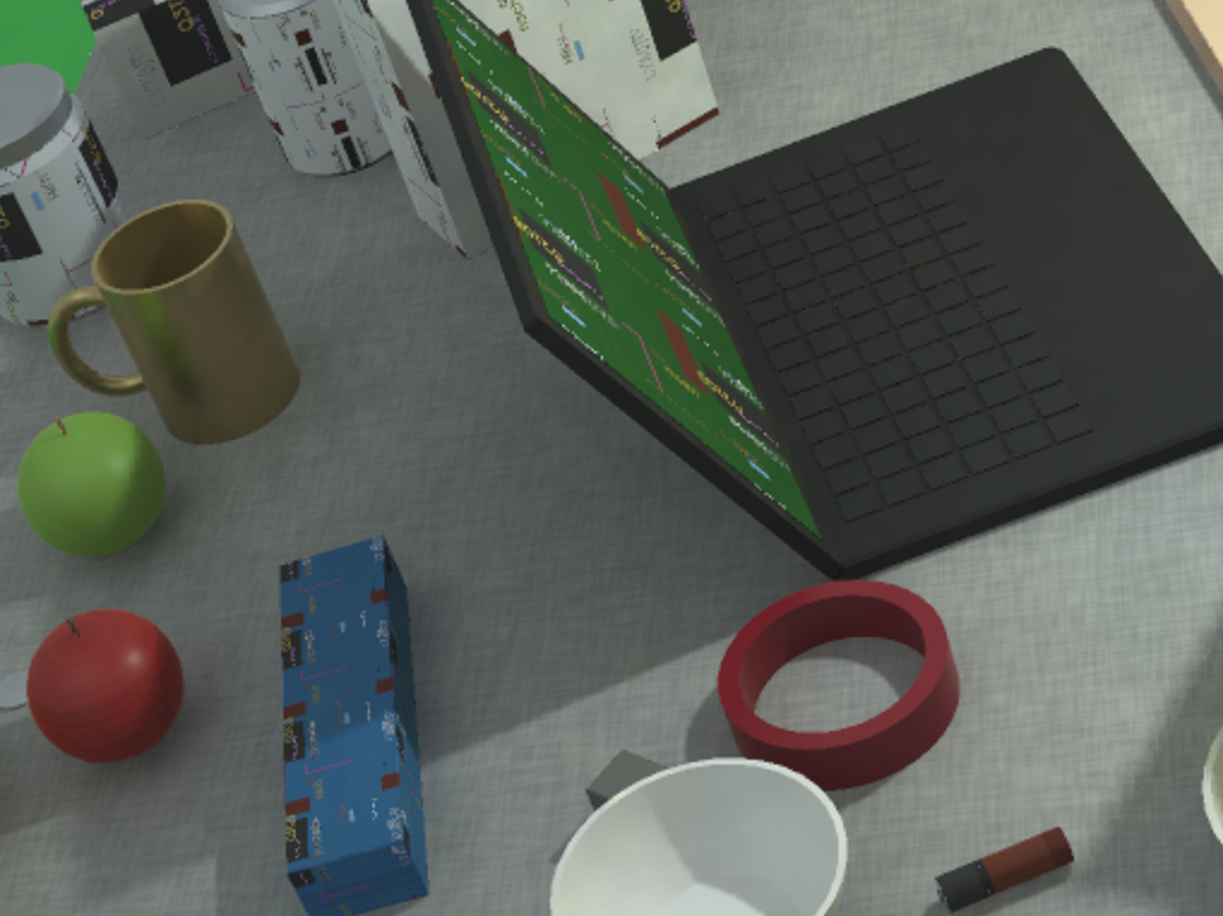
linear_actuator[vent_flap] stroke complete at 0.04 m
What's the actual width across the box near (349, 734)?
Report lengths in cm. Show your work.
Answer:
Distance ≈ 124.5 cm
Edge pixels: (284, 735), (415, 725)
Size in the image = sqrt((415 - 284)^2 + (735 - 725)^2) = 131 px
Focal length ≈ 3040 px
True size = distance * size in the image / focal length = 124.5 * 131 / 3040 = 5.4 cm
